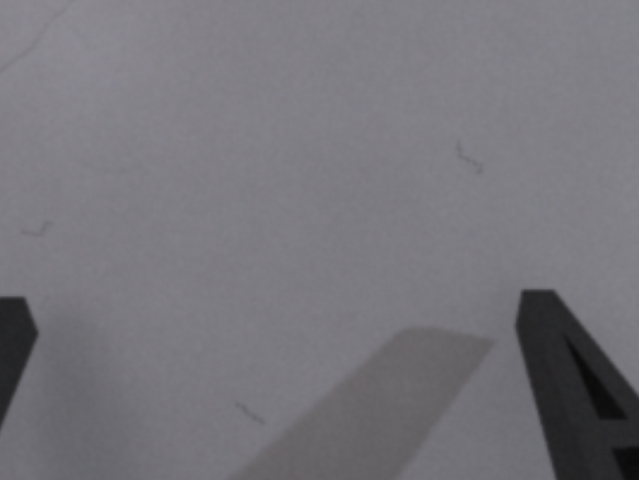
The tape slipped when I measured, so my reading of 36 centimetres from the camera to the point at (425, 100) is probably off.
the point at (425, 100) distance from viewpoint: 11 centimetres
